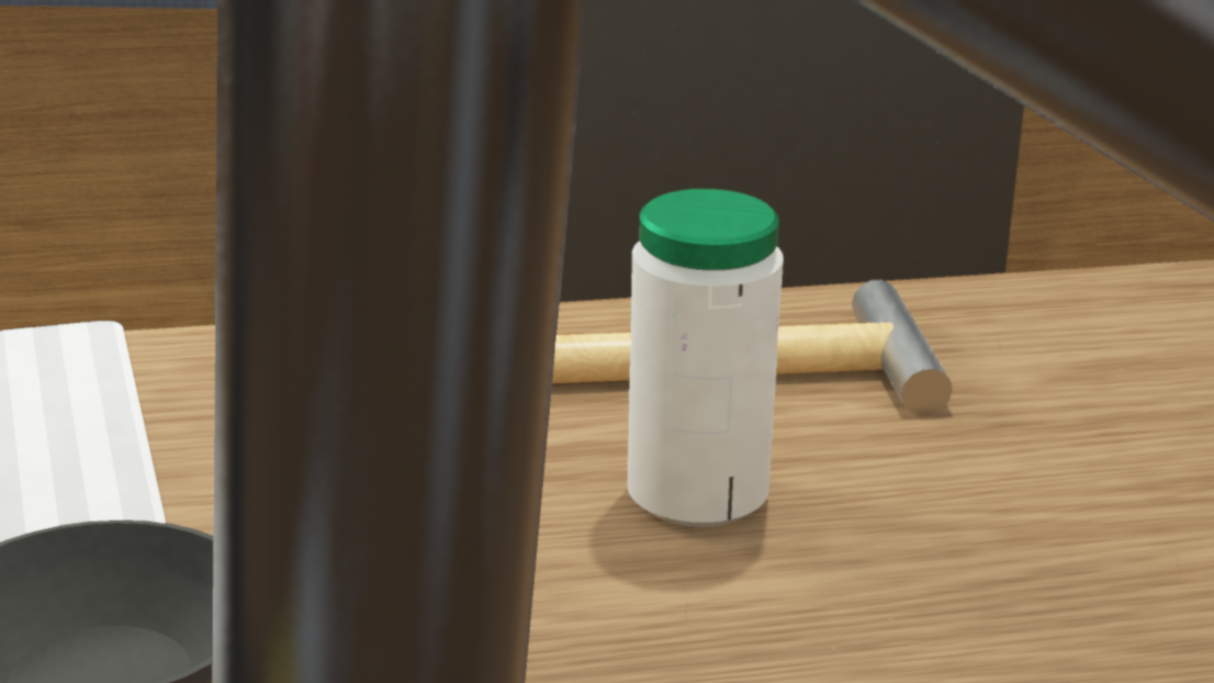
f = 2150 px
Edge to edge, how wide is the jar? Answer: Around 6.5 centimetres.
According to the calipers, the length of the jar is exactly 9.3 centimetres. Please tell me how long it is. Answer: 9.3 centimetres.
